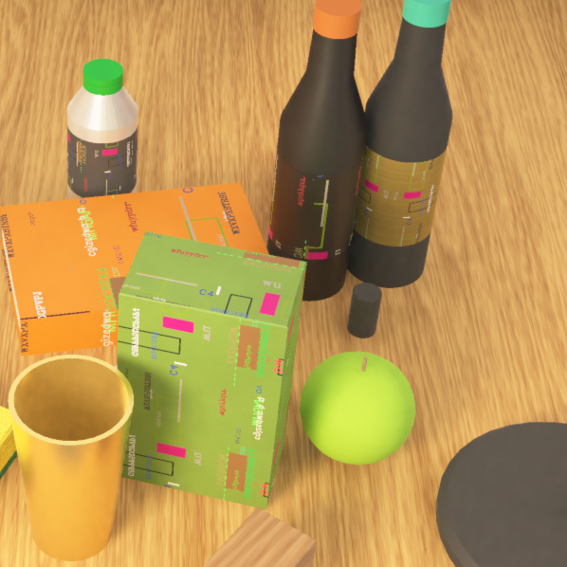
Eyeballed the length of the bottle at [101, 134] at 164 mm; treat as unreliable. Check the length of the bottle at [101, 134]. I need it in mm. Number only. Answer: 106
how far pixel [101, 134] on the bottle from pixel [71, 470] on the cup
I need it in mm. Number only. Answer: 341
